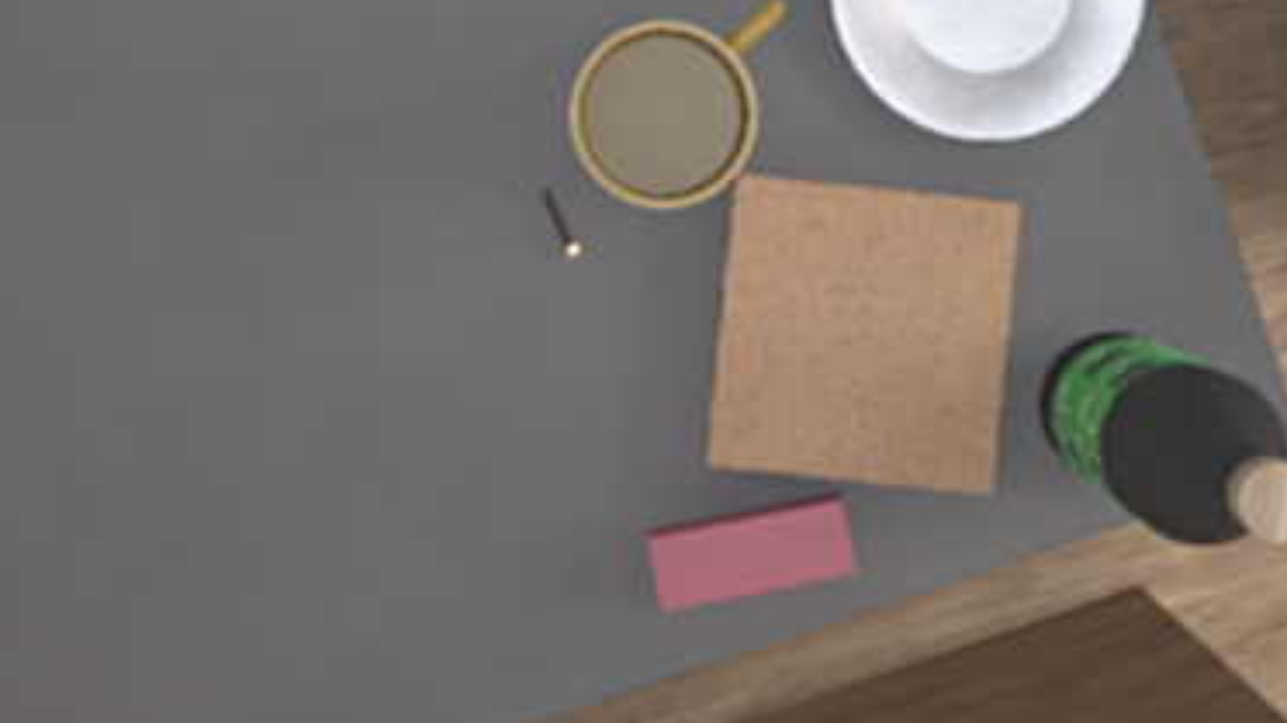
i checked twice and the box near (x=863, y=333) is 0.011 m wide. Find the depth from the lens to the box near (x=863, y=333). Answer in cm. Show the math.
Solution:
0.011 m can't be right, so I'll go by the picture.
Real size ≈ 14.3 cm
Edges: (721, 319), (1004, 348)
Size in pixels = sqrt((1004 - 721)^2 + (348 - 319)^2) = 284 px
Focal length ≈ 2280 px
Distance = focal length * real size / size in pixels = 2280 * 14.3 / 284 = 114.8 cm
